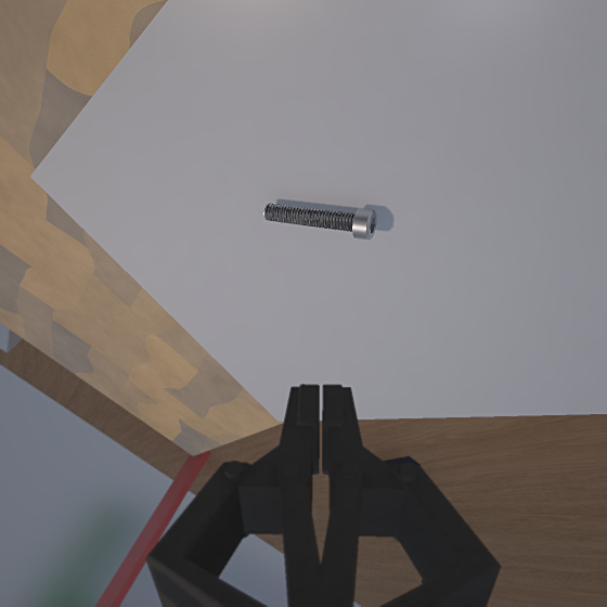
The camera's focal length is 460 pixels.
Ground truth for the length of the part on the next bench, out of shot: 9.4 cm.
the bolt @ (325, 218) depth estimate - 29 cm
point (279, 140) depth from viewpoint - 28 cm
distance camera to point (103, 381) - 73 cm
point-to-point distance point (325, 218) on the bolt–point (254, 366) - 24 cm
